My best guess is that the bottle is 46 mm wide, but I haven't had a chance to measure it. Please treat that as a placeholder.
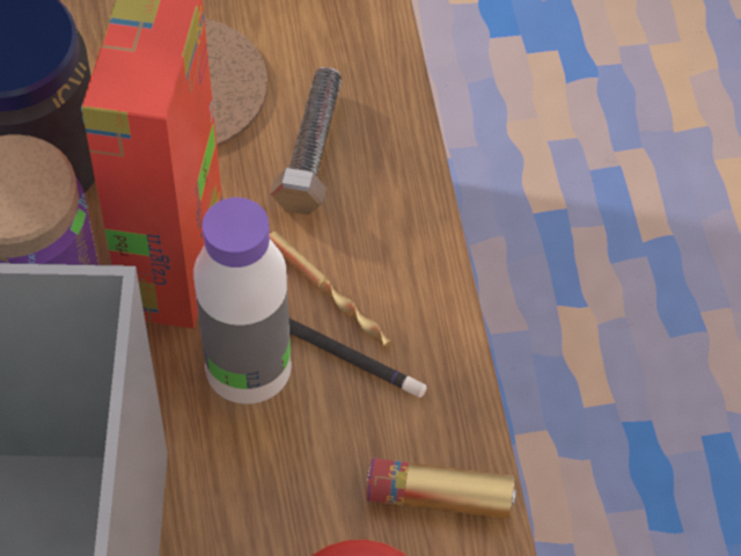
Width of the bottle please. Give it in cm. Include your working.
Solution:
Depth ≈ 92.7 cm
Endpoints: (197, 304), (286, 297)
Apparent size = √((286 − 197)² + (304 − 297)²) = 89 px
Focal length ≈ 1960 px
Physical size = depth × apparent size ÷ focal length = 92.7 × 89 ÷ 1960 = 4.2 cm
